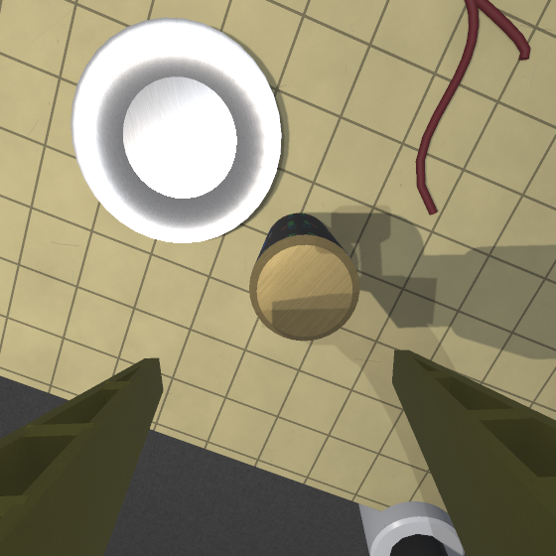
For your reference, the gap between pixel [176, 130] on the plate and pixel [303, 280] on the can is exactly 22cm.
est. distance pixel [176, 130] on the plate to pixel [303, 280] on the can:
22cm.
